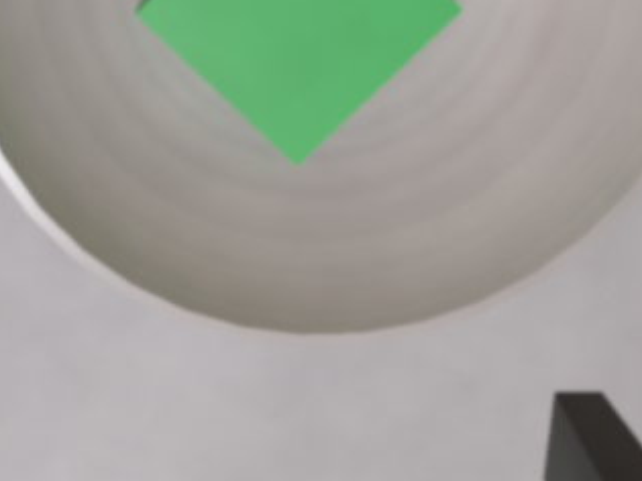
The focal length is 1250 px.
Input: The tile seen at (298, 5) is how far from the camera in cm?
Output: Depth: 30.3 cm.
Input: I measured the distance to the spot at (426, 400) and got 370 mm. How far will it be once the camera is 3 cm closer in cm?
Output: It works out to 34 cm.
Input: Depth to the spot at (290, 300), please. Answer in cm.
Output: It's 31.5 cm away.
